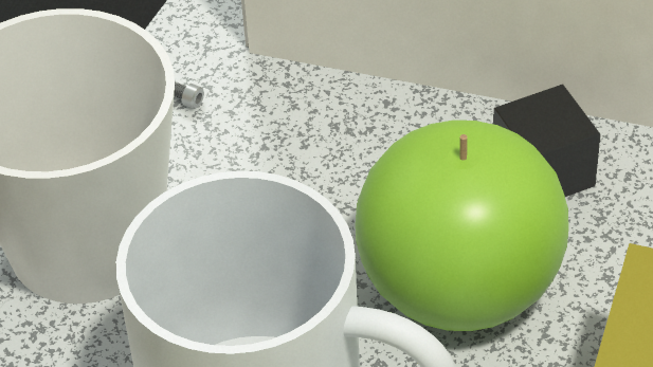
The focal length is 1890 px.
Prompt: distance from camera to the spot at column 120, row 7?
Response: 193.4 cm.

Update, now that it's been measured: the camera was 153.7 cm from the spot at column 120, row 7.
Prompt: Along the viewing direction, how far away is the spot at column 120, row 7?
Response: 153.7 cm.

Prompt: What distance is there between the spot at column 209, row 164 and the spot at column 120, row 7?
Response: 96.4 cm.

